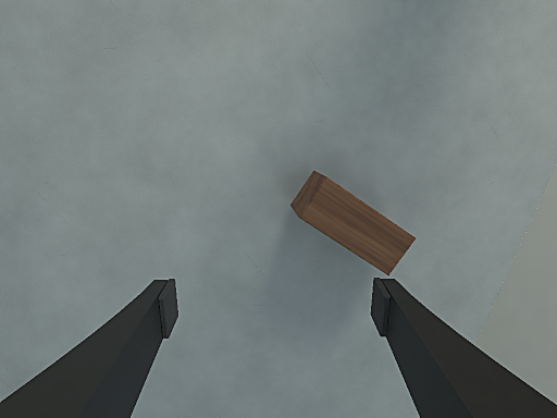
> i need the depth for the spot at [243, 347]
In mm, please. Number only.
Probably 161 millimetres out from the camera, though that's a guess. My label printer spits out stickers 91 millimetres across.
334
